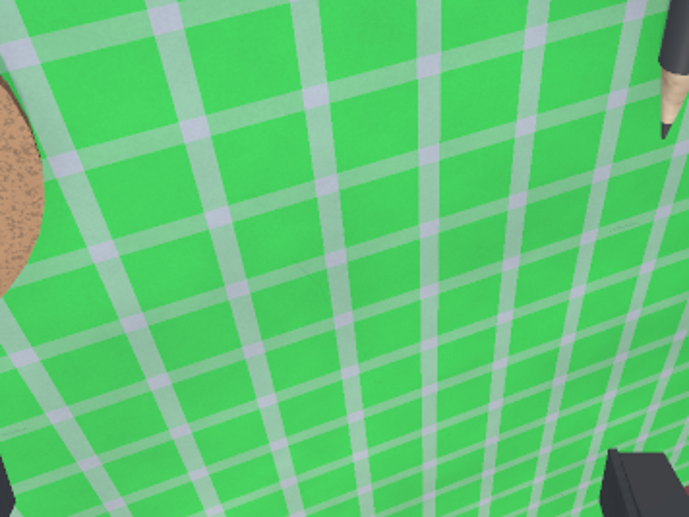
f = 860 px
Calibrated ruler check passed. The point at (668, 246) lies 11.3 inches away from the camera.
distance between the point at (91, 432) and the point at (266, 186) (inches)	3.8
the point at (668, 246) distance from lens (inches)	11.3
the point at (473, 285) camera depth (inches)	10.4
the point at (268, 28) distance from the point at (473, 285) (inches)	4.6
